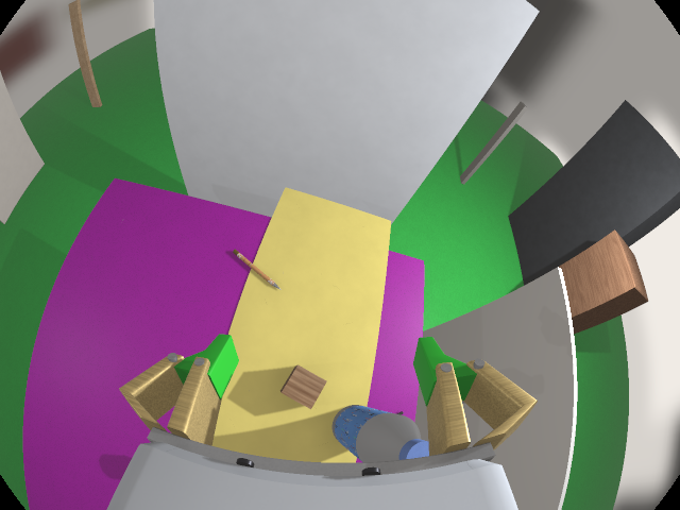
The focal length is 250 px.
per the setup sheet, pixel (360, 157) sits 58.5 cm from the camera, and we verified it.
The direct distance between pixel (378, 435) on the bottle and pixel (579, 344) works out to 249.3 cm.
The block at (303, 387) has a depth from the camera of 28.6 cm.
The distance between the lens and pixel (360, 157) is 58.5 cm.
